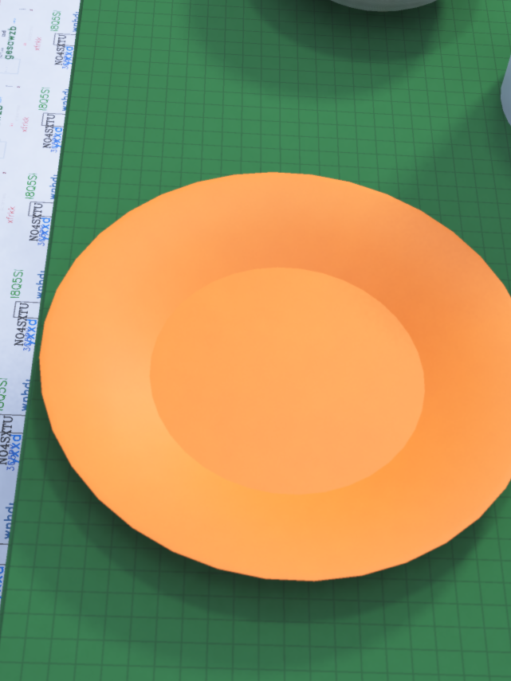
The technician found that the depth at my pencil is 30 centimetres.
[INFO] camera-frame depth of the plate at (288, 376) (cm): 48
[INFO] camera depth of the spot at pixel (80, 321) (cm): 48
